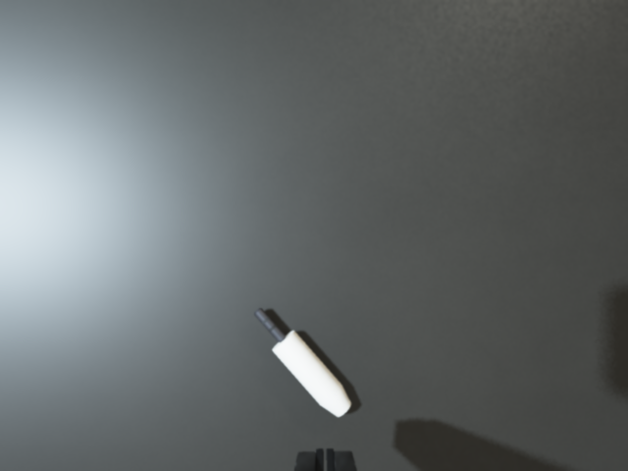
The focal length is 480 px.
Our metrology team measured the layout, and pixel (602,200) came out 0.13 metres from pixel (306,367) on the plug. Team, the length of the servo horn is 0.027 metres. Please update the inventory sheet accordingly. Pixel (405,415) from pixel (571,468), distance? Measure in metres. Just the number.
0.065
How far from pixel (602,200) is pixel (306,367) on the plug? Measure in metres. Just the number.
0.13
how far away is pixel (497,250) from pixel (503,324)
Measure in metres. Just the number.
0.028
